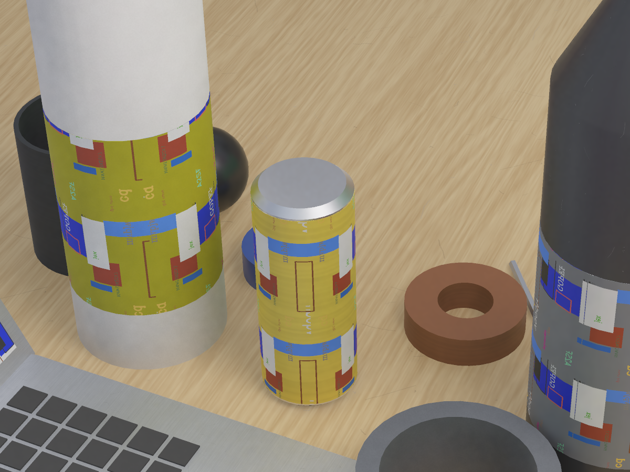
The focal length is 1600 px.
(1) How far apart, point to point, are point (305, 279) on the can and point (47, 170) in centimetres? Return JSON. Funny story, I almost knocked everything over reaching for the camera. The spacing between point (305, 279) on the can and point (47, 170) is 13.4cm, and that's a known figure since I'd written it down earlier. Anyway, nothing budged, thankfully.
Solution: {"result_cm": 13.4}
